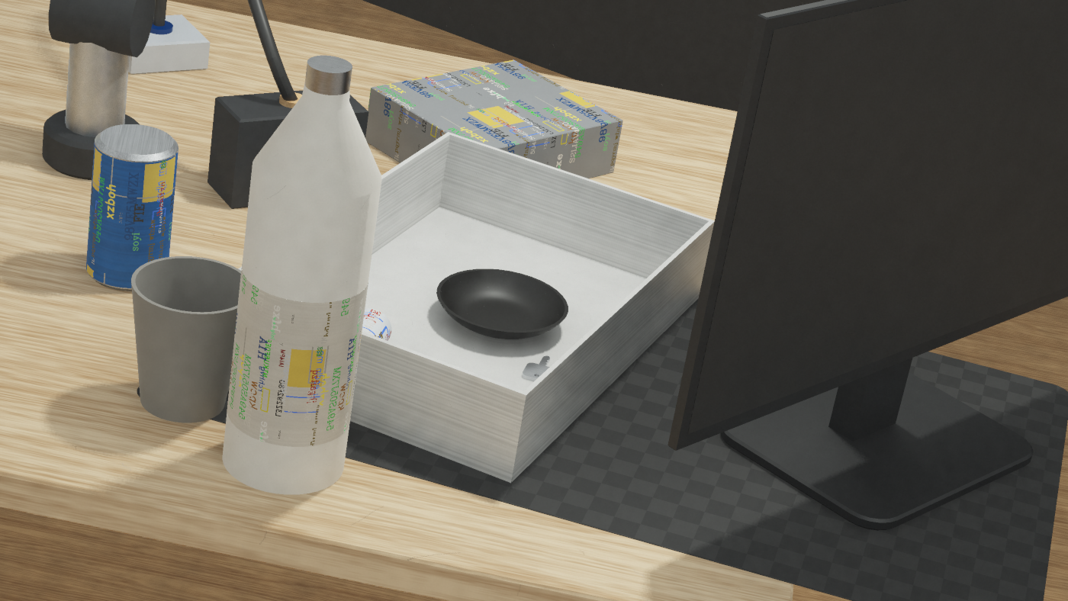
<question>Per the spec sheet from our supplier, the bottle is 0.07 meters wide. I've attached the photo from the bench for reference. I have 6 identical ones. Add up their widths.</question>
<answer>0.42 meters.</answer>
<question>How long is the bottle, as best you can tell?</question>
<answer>Roughly 0.26 meters.</answer>
